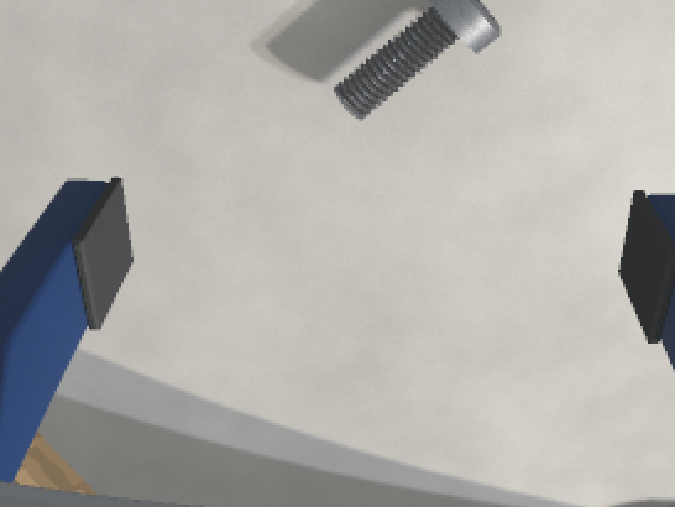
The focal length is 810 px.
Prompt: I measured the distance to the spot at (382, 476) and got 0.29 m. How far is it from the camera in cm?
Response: 29 cm

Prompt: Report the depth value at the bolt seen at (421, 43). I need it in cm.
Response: 19 cm

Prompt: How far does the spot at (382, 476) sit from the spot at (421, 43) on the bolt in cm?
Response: 16.6 cm

